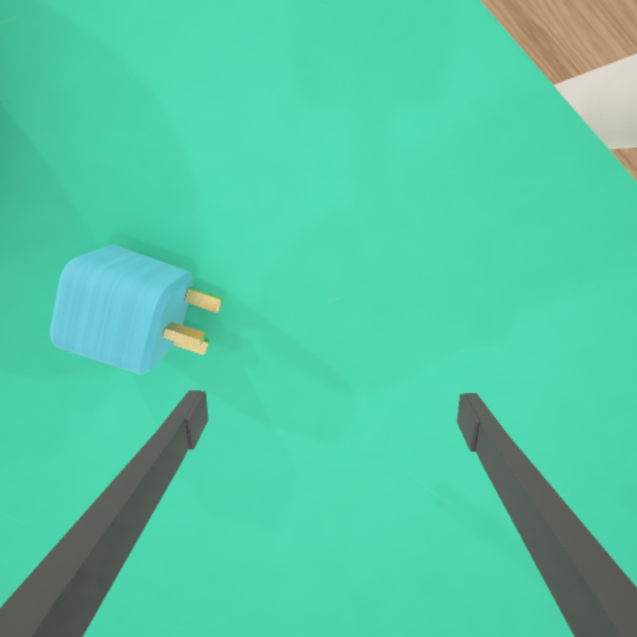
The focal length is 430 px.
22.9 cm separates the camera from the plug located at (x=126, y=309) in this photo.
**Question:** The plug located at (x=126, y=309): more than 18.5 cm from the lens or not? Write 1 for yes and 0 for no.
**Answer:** 1

